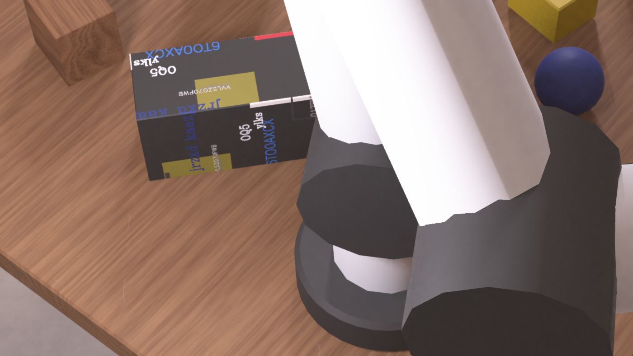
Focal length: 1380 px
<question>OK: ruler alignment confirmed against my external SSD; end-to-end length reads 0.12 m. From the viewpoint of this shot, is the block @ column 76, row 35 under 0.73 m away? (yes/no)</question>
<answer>no</answer>
